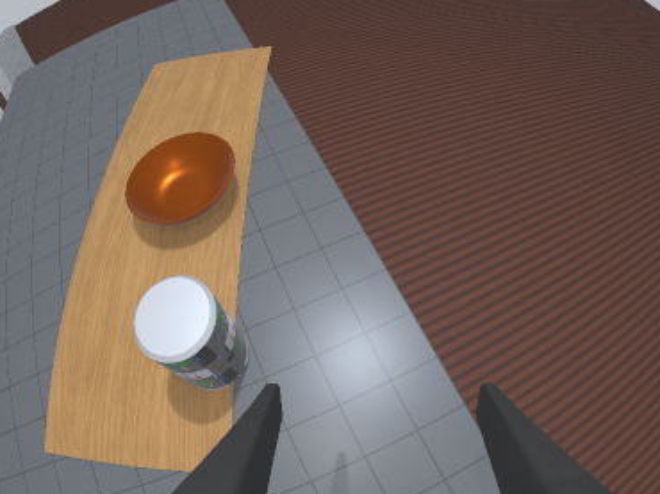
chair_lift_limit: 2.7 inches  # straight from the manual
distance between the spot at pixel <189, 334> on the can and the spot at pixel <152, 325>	1.4 inches
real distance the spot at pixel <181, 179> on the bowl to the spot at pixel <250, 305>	8.4 inches
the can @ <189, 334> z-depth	11.2 inches
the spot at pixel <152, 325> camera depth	11.4 inches
